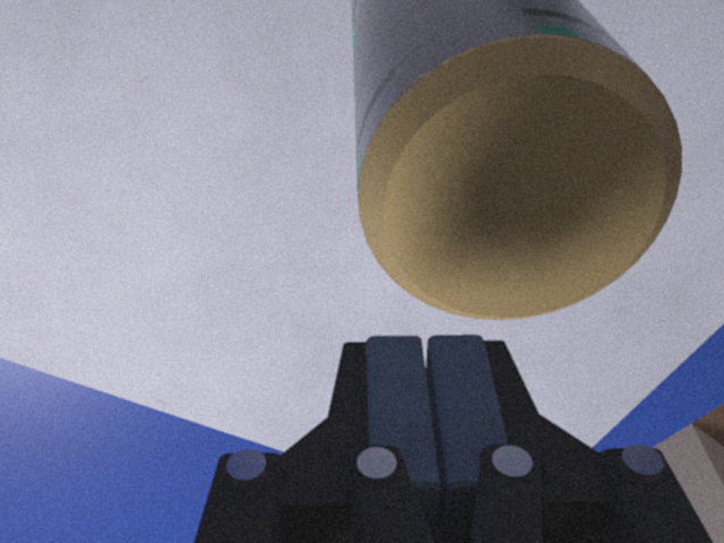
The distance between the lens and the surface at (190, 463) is 359 mm.
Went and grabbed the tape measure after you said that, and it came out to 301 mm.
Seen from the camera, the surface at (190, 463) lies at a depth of 301 mm.
